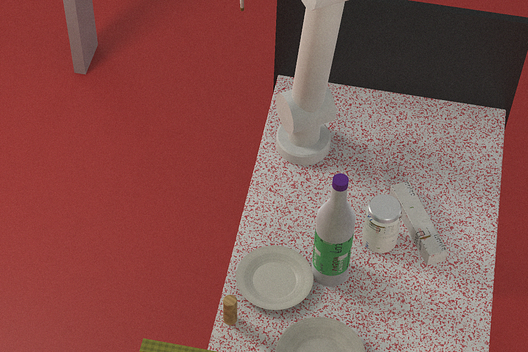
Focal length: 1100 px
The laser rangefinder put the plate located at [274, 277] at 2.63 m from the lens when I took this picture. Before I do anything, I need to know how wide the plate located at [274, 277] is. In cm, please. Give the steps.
Distance ~ 263.0 cm, as given
Edge pixels: (236, 277), (313, 277)
Apparent span = 313 - 236 = 77 px
True span = distance * apparent span / focal length = 263.0 * 77 / 1100 = 18.4 cm
